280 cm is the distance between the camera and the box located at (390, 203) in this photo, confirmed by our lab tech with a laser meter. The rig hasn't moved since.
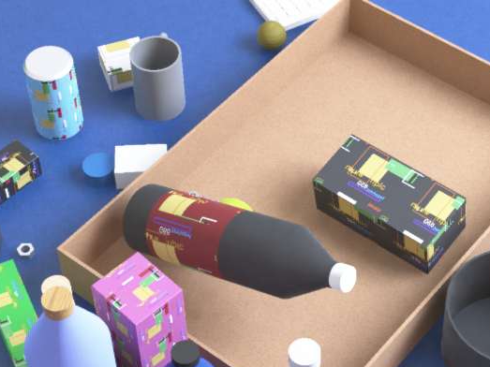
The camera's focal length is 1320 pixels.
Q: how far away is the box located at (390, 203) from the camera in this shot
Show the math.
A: Depth = 280.0 cm (from the question)
Answer: 280.0 cm
